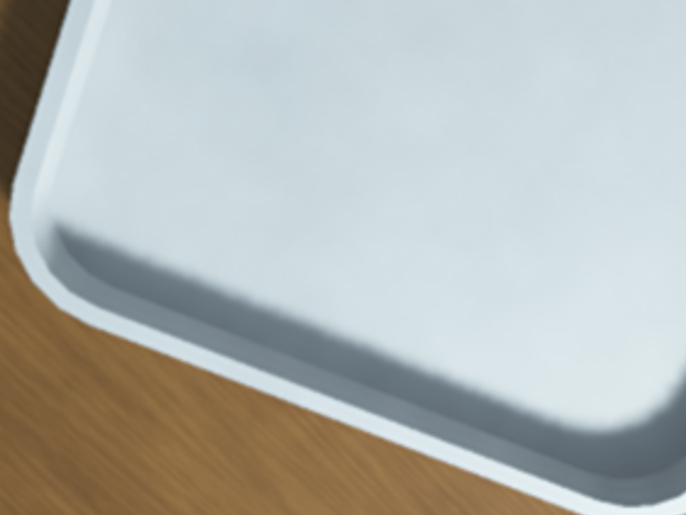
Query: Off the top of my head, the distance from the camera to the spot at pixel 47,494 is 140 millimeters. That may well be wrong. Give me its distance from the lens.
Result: around 412 millimeters
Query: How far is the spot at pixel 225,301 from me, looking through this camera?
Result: around 380 millimeters
